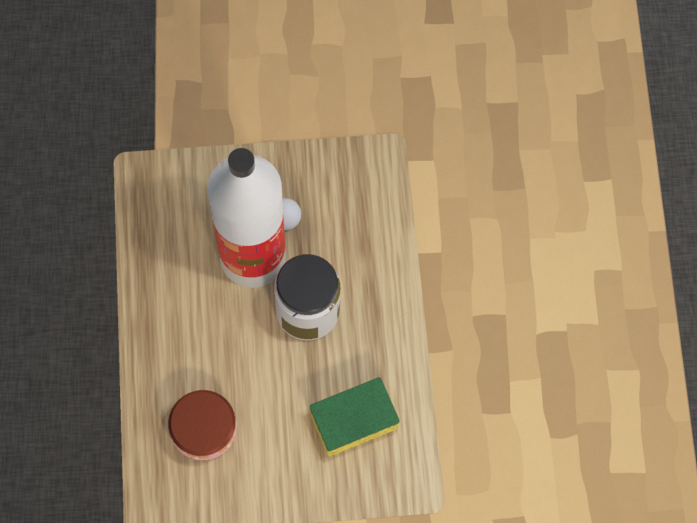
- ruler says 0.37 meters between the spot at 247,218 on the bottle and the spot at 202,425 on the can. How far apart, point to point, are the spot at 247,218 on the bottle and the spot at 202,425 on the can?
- 0.37 meters
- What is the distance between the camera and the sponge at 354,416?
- approximately 2.22 meters
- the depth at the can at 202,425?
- approximately 2.22 meters
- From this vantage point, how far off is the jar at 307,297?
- approximately 2.19 meters
